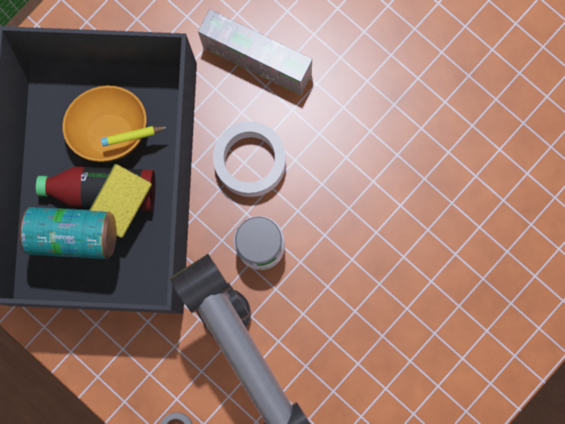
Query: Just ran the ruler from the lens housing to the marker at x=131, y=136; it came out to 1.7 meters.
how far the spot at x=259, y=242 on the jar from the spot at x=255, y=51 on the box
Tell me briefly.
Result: I get 0.28 meters.
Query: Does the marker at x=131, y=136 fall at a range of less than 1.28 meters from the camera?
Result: No.
